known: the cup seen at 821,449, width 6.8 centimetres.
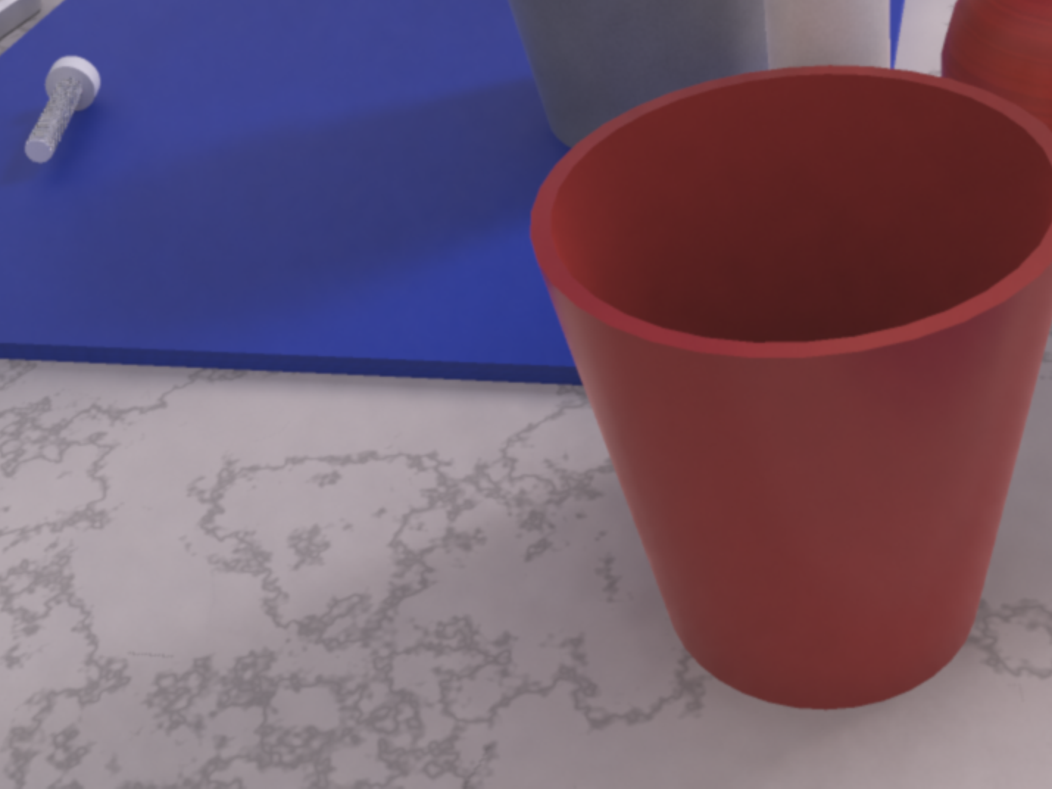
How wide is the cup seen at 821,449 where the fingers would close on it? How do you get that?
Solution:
Physical span = 6.8 cm (as stated)
Answer: 6.8 cm
